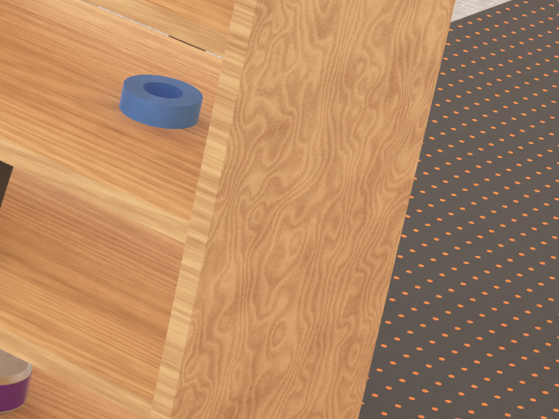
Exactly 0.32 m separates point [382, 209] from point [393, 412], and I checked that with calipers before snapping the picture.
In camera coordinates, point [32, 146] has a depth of 2.3 m.
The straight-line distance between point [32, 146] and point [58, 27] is 0.27 m.
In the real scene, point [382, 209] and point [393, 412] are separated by 0.32 m, point to point.
